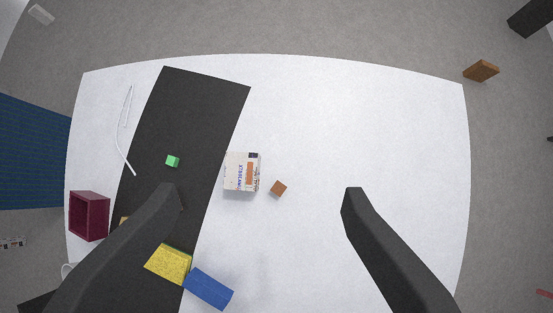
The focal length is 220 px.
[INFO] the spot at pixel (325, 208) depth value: 399 mm
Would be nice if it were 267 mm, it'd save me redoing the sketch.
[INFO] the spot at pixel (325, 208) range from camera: 399 mm
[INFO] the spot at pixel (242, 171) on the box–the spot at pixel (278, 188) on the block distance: 73 mm
